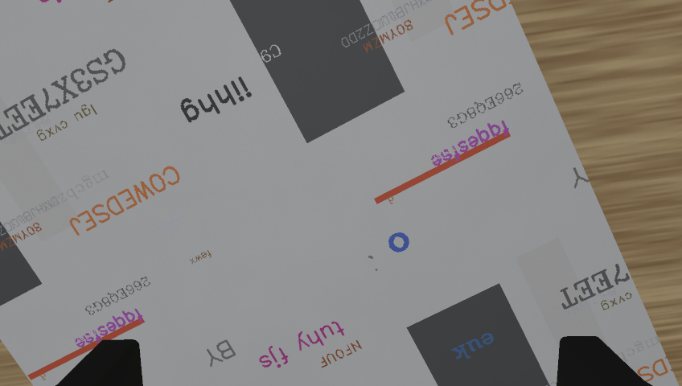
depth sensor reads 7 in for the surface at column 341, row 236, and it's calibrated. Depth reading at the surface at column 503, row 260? The depth is 7.1 in.
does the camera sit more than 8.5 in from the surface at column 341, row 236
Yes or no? No.
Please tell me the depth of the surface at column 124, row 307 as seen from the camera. 7.2 in from the camera.
